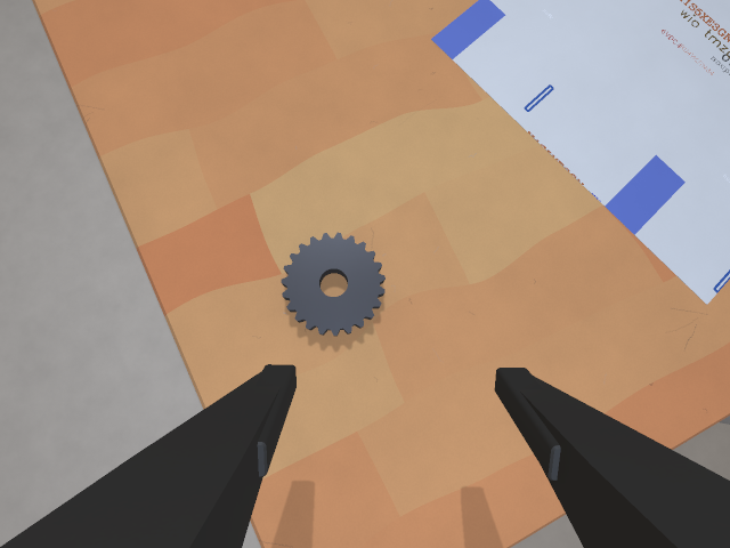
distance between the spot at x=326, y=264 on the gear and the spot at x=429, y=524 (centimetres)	13
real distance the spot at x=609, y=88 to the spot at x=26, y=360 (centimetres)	96
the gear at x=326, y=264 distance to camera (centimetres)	20
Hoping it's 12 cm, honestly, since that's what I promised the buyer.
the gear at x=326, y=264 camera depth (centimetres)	20
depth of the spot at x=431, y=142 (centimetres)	23
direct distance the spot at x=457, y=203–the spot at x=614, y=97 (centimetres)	11
